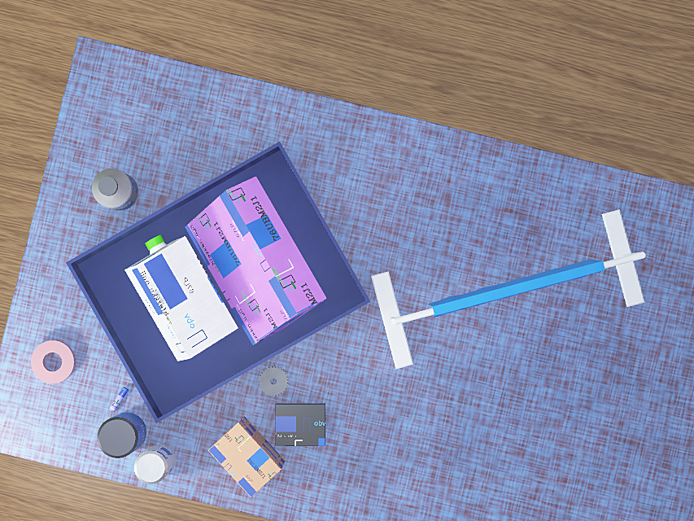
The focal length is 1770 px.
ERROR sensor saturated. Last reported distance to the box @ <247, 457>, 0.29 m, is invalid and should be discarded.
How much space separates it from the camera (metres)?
around 2.8 m
